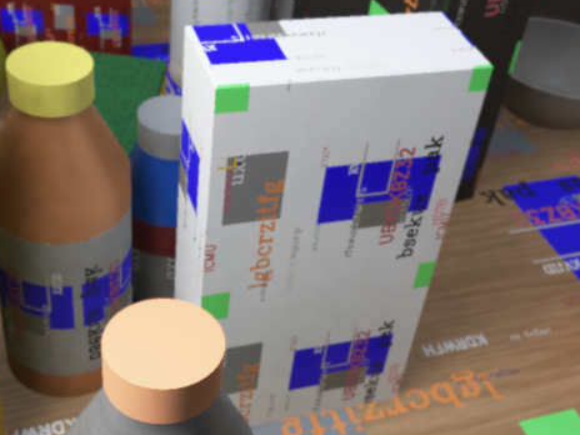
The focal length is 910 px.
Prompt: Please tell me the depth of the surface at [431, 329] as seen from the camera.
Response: 17.9 inches.

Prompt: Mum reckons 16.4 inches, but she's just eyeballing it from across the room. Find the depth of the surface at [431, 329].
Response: Depth: 17.9 inches.

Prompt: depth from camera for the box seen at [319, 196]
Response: Its depth is about 12.6 inches.

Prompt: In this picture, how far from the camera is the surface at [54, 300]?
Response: The surface at [54, 300] sits about 14.1 inches away.

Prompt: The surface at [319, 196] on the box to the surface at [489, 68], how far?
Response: Just about 2.9 inches.

